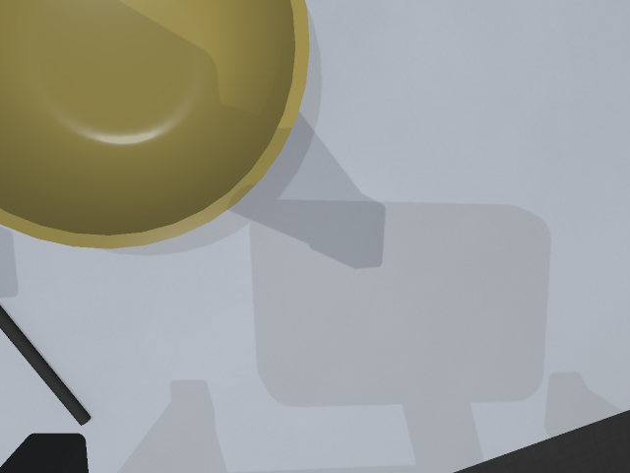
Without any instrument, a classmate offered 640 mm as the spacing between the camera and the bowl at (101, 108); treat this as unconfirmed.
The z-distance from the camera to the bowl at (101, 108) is 137 mm.
